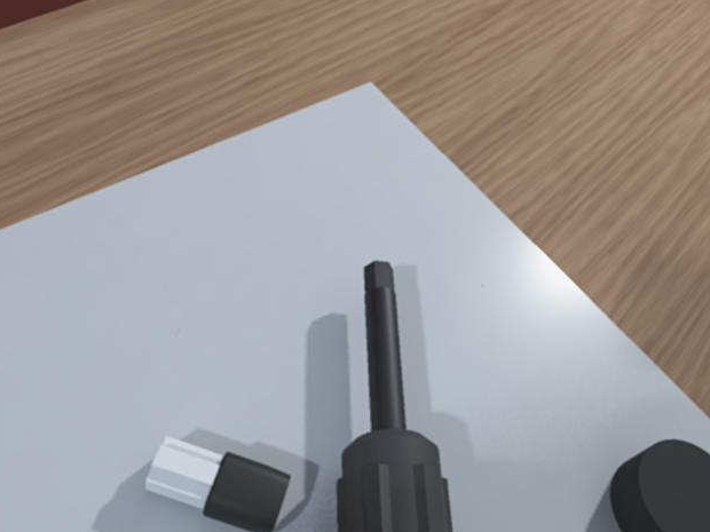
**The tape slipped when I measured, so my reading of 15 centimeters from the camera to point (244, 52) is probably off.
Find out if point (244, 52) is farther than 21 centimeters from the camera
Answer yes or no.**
yes

